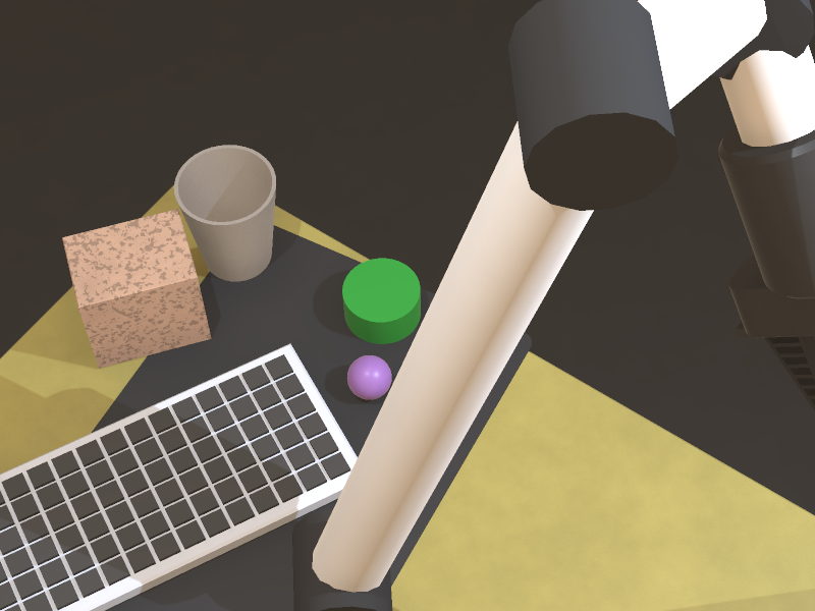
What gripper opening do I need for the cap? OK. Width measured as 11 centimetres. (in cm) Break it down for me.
True size = 11.0 cm (your figure)
So the width is 11.0 cm.
